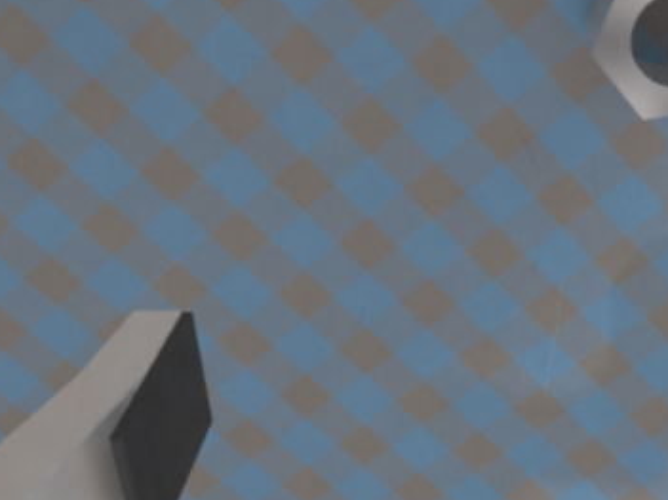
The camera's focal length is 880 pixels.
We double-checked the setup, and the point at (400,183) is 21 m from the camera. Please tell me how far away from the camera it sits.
It looks closer to 21 cm, so I'd double-check that 21 m.

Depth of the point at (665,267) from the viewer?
21 cm.

